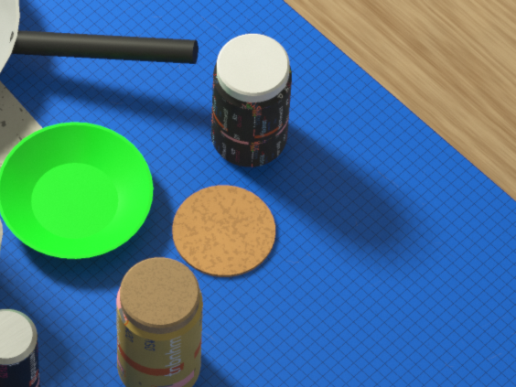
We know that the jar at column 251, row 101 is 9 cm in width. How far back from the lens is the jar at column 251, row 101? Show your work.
Actual size = 9.0 cm (from the question)
Edges: (213, 98), (289, 102)
Apparent size = √((289 - 213)² + (102 - 98)²) = 76 px
Focal length ≈ 3500 px
Depth = focal length · actual size / apparent size = 3500 · 9.0 / 76 = 414.5 cm
